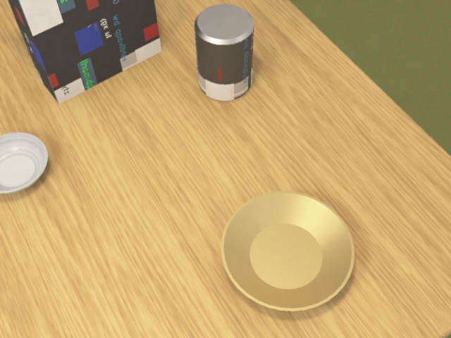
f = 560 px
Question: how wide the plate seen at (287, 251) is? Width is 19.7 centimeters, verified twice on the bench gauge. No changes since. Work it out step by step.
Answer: True span = 19.7 cm (from the question)
Answer: 19.7 cm
